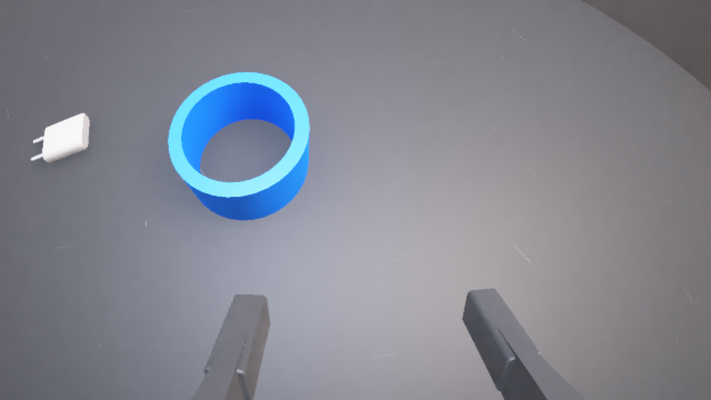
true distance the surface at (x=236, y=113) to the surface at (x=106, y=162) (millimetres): 121
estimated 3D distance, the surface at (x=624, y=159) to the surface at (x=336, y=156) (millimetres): 324
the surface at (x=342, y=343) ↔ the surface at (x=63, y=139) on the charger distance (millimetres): 284
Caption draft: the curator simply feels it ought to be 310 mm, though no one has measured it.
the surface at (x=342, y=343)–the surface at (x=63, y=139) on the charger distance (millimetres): 284
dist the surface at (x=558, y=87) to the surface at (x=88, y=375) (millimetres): 517
